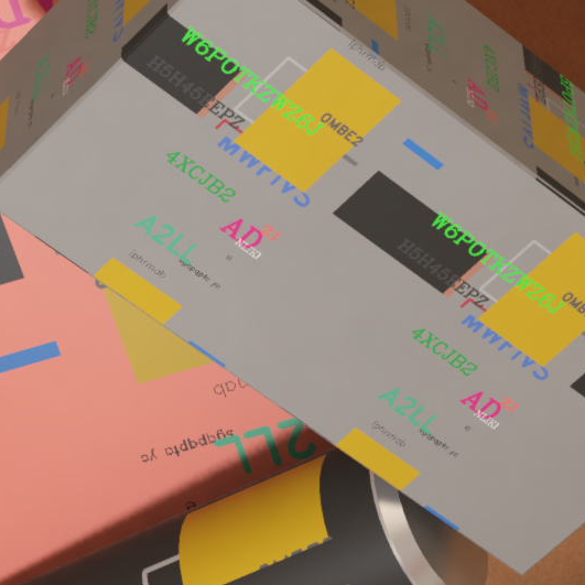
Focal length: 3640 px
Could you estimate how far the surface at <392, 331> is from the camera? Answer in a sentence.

Along the camera's viewing axis, the surface at <392, 331> is 87.8 cm out.

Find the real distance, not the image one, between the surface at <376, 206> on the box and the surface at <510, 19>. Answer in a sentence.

The Euclidean distance from the surface at <376, 206> on the box to the surface at <510, 19> measures 27.3 cm.

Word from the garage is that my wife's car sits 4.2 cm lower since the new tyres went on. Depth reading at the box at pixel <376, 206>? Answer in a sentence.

The range from the camera to the box at pixel <376, 206> is 85.7 cm.

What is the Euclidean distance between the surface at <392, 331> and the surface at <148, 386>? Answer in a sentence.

The straight-line distance between the surface at <392, 331> and the surface at <148, 386> is 10.8 cm.

